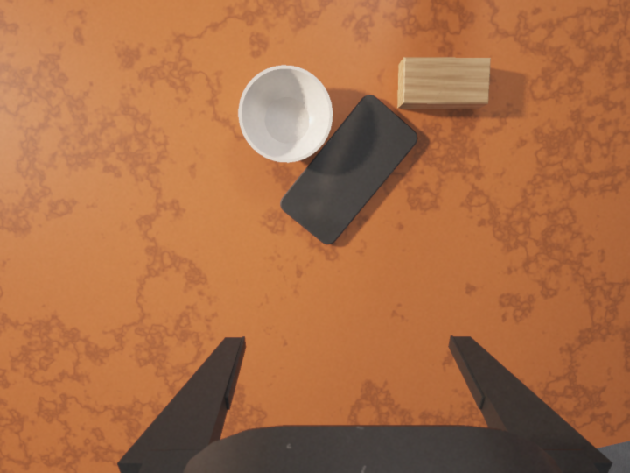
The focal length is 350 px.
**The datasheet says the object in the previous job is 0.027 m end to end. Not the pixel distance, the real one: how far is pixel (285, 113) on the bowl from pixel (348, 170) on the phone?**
Approx. 0.09 m

